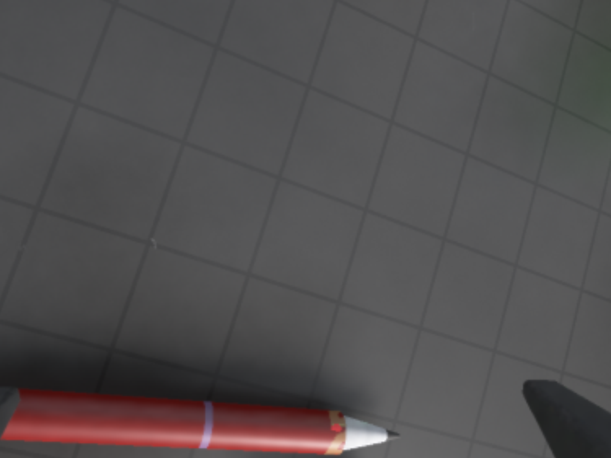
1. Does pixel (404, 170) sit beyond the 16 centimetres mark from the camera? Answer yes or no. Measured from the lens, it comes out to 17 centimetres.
Yes.
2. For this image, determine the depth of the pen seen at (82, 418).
13 centimetres.
